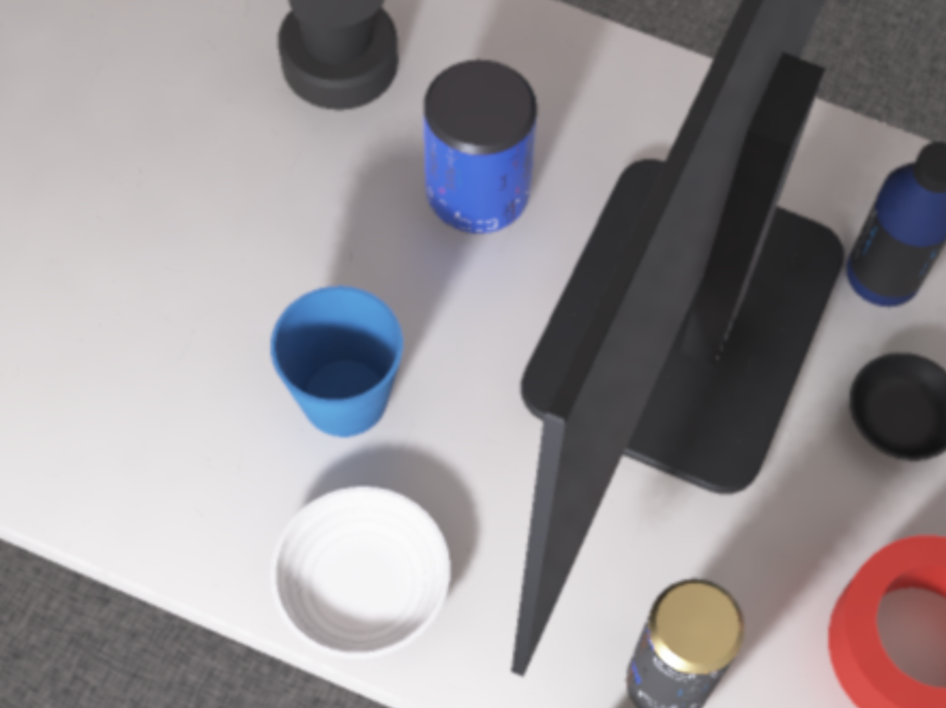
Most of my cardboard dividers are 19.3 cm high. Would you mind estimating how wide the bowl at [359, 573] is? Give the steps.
Distance from the camera ≈ 97.1 cm
Edges: (298, 634), (421, 511)
Apparent span = sqrt((421 - 298)^2 + (634 - 511)^2) = 174 px
Focal length ≈ 1570 px
Actual span = distance from the camera * apparent span / focal length = 97.1 * 174 / 1570 = 10.8 cm
